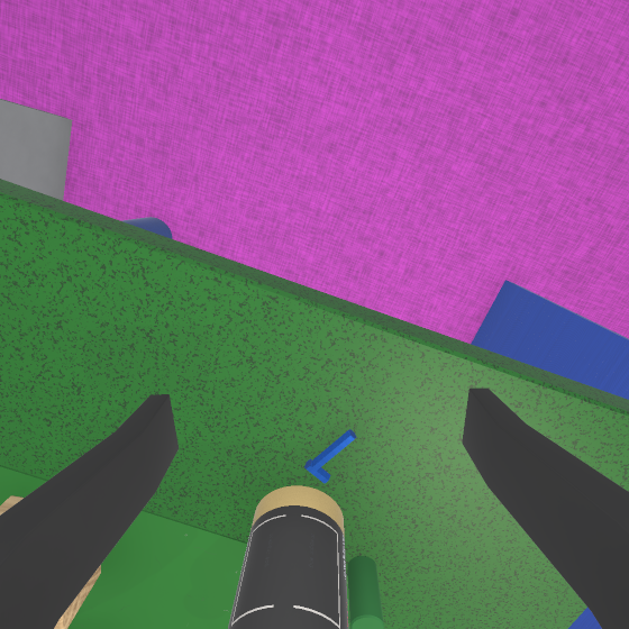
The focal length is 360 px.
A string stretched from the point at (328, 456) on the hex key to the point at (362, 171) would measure 69 centimetres.
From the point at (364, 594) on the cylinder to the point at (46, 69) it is 103 centimetres.
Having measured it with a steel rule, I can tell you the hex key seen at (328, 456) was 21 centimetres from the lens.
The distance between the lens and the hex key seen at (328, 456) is 21 centimetres.
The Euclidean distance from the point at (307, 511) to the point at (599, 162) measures 93 centimetres.
